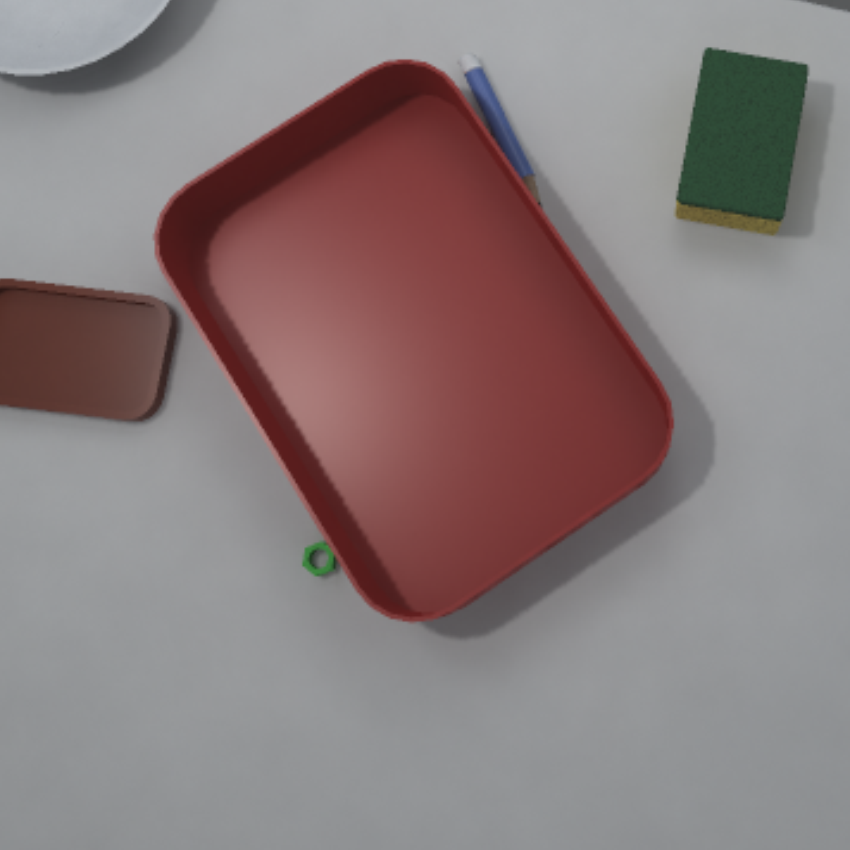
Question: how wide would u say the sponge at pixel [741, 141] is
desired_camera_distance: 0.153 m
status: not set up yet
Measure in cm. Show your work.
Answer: Distance ≈ 69.5 cm
Opposite edges: (689, 133), (793, 150)
Apparent size = √((793 − 689)² + (150 − 133)²) = 105 px
Focal length ≈ 1280 px
Real size = distance × apparent size ÷ focal length = 69.5 × 105 ÷ 1280 = 5.7 cm
